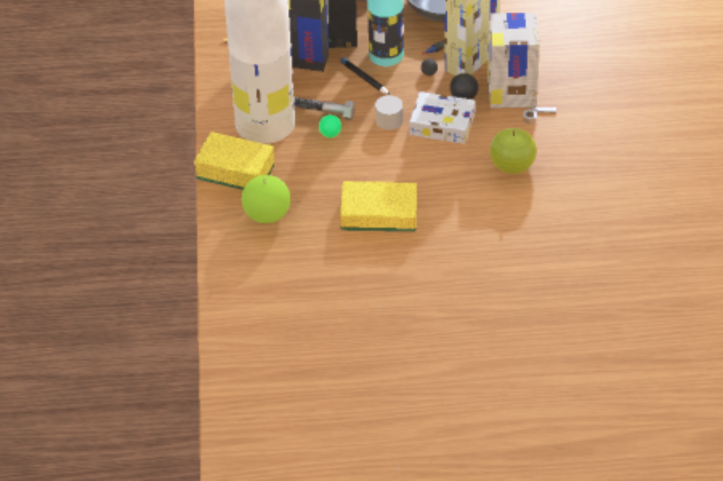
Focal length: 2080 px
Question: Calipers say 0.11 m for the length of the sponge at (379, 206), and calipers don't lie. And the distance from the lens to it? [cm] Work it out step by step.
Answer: Actual size = 11.0 cm (your figure)
Opposite edges: (342, 205), (416, 207)
Apparent size = sqrt((416 - 342)**2 + (207 - 205)**2) = 74 px
Depth = focal length * actual size / apparent size = 2080 * 11.0 / 74 = 309.2 cm
